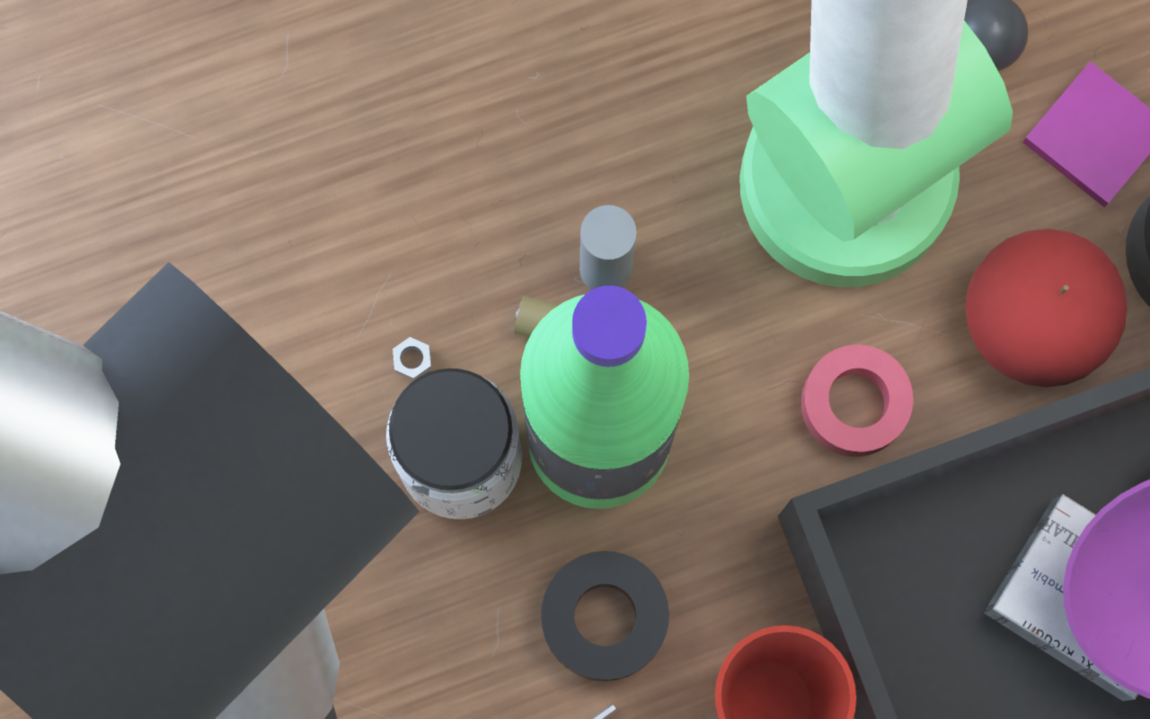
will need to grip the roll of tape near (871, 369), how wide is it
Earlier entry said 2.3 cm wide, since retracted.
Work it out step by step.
Distance from the camera: about 116.7 cm
Opposite edges: (801, 400), (912, 400)
Size in pixels = 912 - 801 = 111 px
Focal length: about 2220 px
Physical size = distance from the camera * size in pixels / focal length = 116.7 * 111 / 2220 = 5.8 cm
